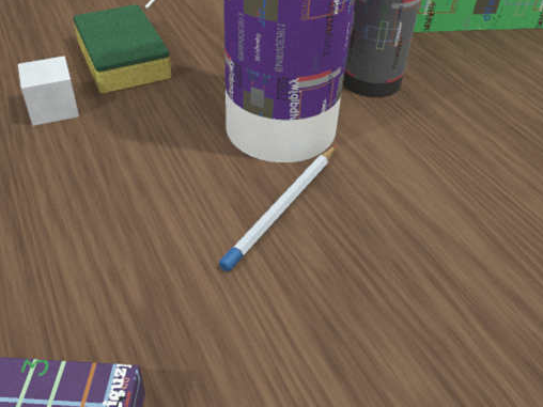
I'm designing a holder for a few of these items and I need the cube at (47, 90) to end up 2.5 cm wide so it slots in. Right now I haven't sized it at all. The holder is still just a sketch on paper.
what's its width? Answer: 3.6 cm
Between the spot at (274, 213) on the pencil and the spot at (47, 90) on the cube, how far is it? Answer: 20.3 cm
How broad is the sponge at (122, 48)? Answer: 6.7 cm
